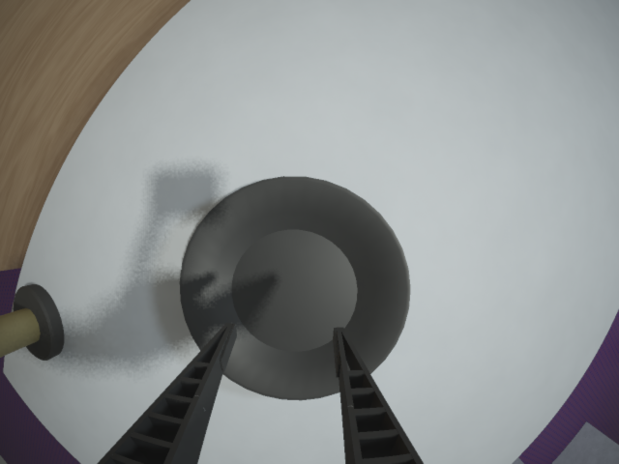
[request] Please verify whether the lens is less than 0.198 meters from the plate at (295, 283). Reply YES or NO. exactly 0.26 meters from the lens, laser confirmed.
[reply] NO
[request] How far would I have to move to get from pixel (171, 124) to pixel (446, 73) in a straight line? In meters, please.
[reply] 0.306
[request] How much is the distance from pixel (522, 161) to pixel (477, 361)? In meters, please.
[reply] 0.236
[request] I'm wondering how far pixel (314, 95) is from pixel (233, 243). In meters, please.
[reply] 0.165
